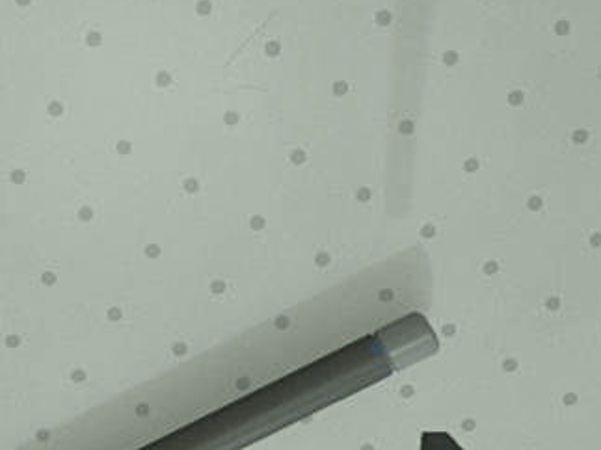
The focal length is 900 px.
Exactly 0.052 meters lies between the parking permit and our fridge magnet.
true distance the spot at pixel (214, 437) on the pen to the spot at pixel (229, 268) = 0.033 meters
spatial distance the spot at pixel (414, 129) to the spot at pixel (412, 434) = 0.063 meters
